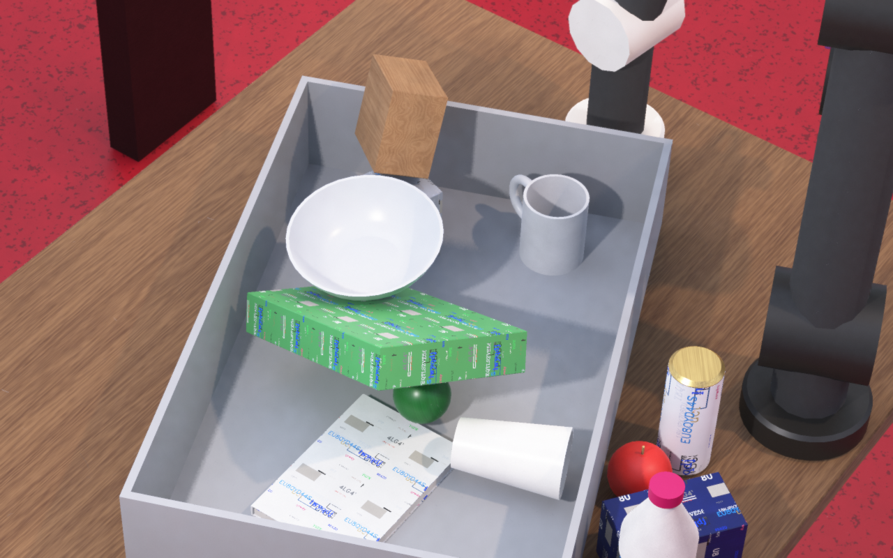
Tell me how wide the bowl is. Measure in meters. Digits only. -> 0.15
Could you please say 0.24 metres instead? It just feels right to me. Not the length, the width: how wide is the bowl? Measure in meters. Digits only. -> 0.15
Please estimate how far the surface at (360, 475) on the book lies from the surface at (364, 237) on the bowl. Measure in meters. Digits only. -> 0.26
